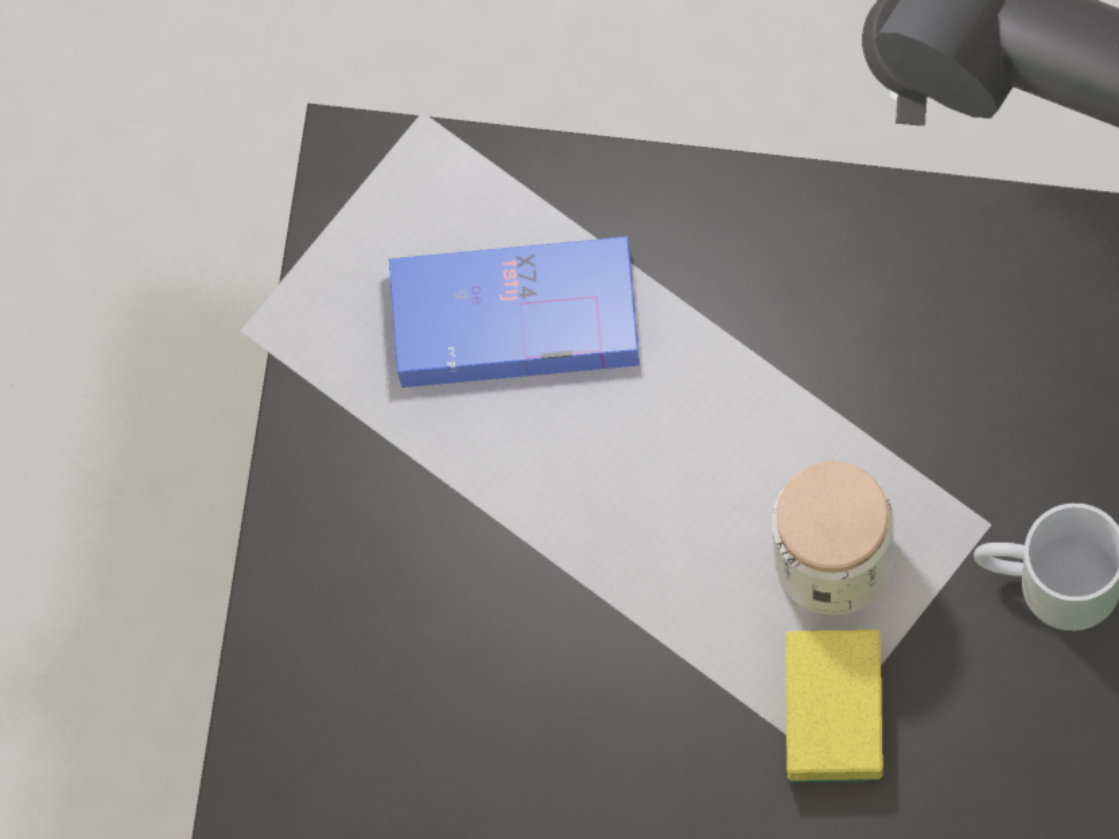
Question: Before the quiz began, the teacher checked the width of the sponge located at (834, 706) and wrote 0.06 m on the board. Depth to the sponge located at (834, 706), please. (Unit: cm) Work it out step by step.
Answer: Actual size ≈ 6.0 cm (given)
Opposite edges: (787, 706), (881, 705)
Size in pixels = sqrt((881 - 787)^2 + (706 - 705)^2) = 94 px
Focal length ≈ 5380 px
Depth = focal length * actual size / size in pixels = 5380 * 6.0 / 94 = 343.4 cm
